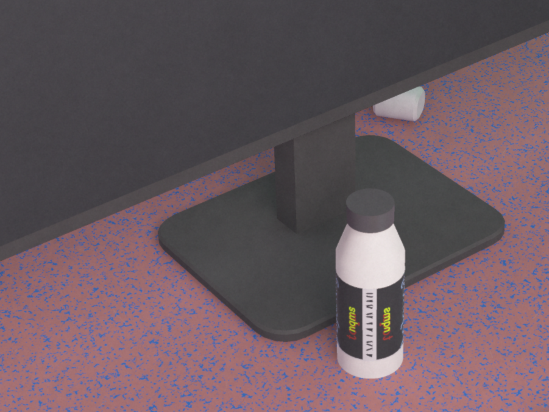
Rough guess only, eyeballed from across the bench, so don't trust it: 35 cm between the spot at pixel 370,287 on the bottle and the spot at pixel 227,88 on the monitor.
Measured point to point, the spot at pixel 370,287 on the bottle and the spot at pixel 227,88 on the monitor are 16 cm apart.
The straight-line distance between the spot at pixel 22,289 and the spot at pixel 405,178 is 30 cm.
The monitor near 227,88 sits 97 cm from the camera.
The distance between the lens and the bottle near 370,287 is 93 cm.
